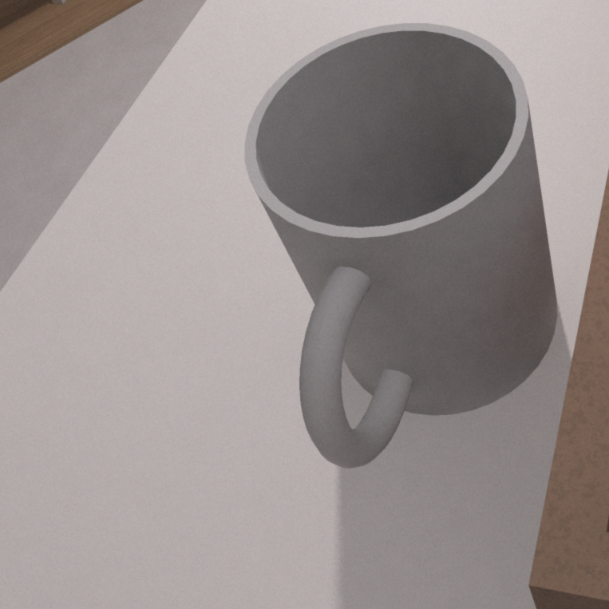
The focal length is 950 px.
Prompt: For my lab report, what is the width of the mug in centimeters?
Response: About 6.7 cm across.

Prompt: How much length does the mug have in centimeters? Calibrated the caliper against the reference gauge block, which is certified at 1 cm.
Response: Estimated 11.5 cm.

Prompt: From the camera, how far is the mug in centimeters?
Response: 23.1 cm, roughly.

